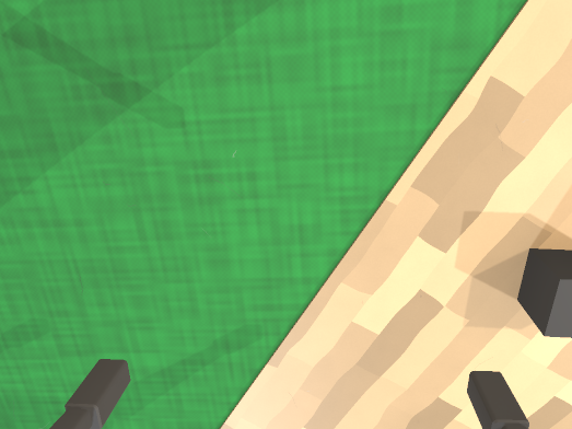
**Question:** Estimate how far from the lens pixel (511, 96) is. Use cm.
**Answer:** 18 cm

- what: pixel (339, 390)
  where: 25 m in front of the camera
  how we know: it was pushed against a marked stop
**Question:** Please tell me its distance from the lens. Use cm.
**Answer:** That 25 m doesn't fit this picture. I'd estimate 25 cm.

